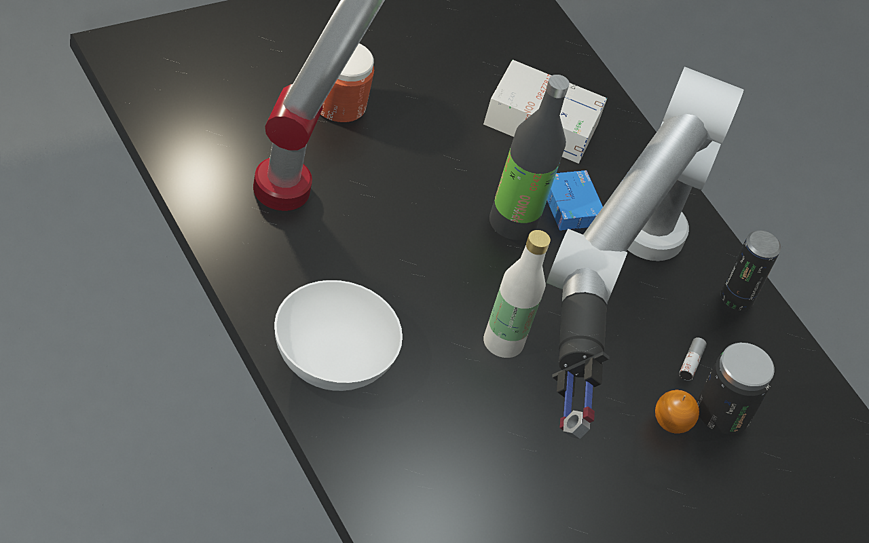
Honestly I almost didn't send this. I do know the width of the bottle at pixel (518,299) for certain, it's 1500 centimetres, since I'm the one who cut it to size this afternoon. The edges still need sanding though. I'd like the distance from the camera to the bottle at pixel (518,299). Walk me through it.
1500 centimetres can't be right, so I'll go by the picture.
Physical size ≈ 5.8 cm
Edge pixels: (500, 287), (540, 300)
Apparent size = sqrt((540 - 500)^2 + (300 - 287)^2) = 42 px
Focal length ≈ 1810 px
Distance from the camera = focal length * physical size / apparent size = 1810 * 5.8 / 42 = 250.0 cm
